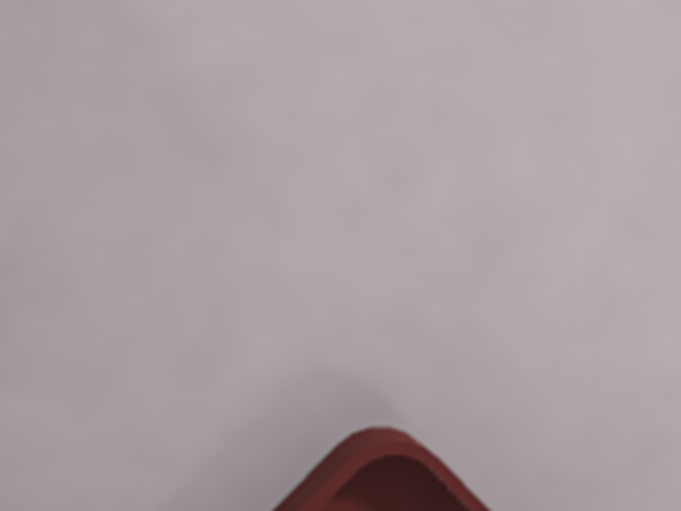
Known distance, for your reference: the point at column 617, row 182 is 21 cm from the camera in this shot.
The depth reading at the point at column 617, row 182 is 21 cm.
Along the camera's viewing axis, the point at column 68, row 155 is 18 cm out.
